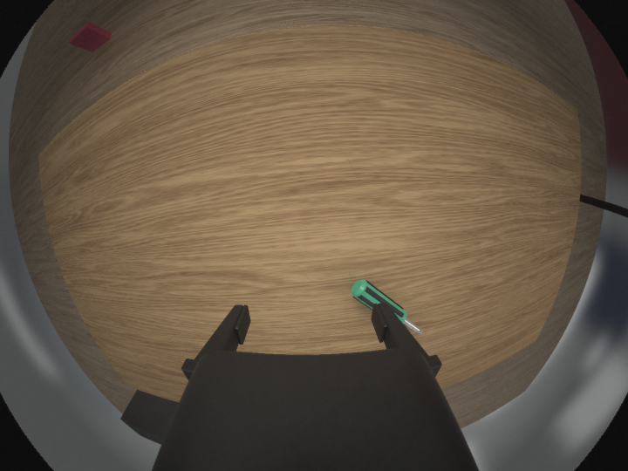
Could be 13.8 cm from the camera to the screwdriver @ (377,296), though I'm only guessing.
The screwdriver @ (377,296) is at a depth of 20.3 cm.
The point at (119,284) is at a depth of 21.6 cm.
